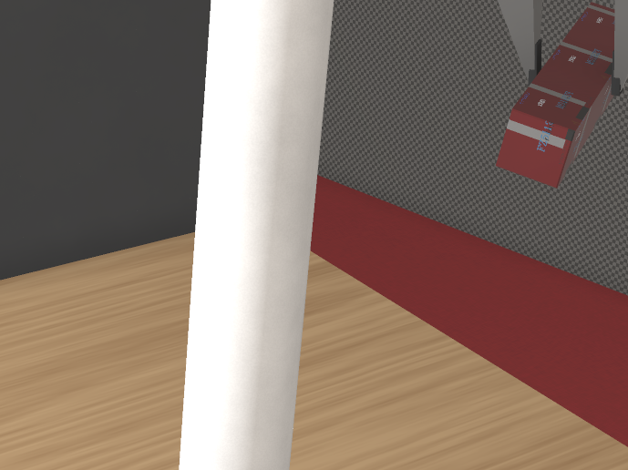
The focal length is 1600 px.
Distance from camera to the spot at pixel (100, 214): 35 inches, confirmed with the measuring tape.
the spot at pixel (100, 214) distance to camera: 35 inches
